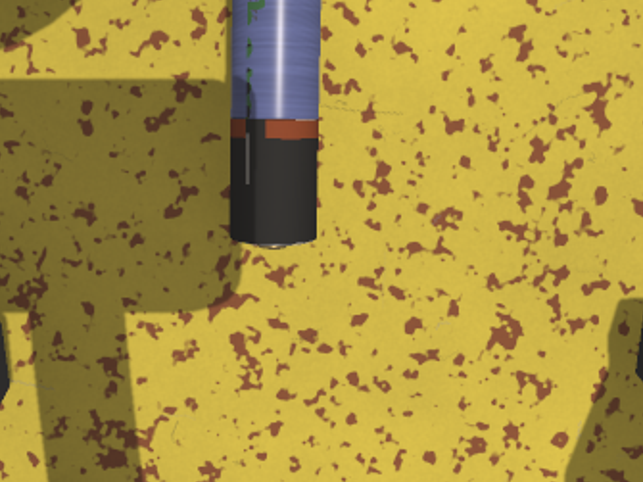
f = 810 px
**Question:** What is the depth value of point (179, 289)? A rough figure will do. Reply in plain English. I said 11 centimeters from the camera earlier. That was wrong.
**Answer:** It's about 14 centimeters away.

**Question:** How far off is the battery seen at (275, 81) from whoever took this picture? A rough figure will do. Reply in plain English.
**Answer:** About 12 centimeters.

